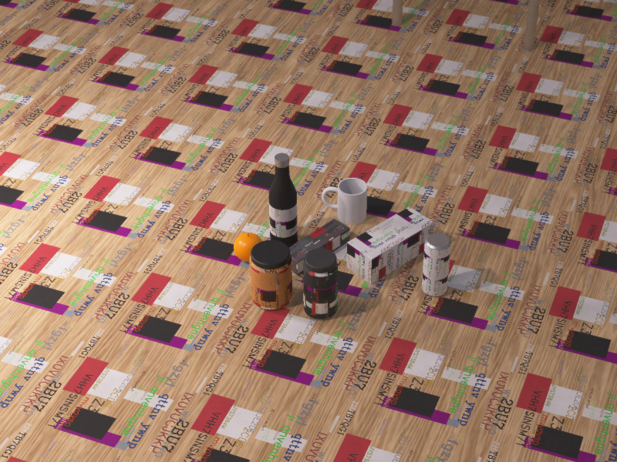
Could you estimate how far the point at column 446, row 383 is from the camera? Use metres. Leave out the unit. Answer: 2.27
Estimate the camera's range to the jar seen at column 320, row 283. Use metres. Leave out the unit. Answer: 2.34
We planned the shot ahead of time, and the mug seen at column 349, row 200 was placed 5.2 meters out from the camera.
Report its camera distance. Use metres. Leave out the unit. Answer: 5.2
